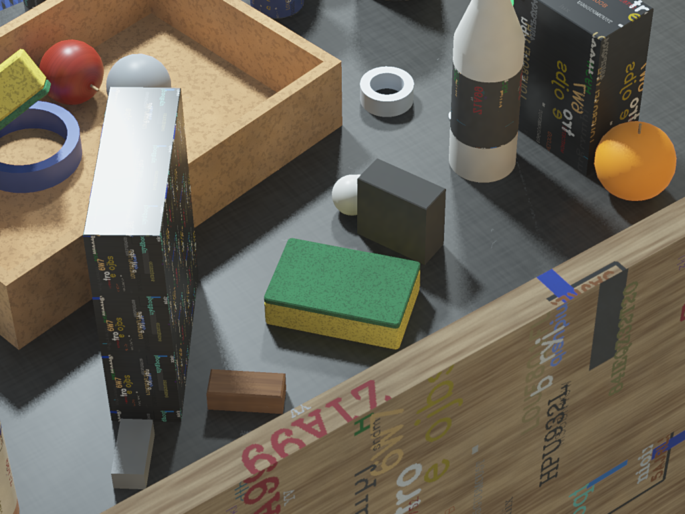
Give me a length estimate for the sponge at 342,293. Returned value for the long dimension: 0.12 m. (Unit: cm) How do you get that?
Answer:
True size ≈ 12.0 cm, as given
Answer: 12.0 cm
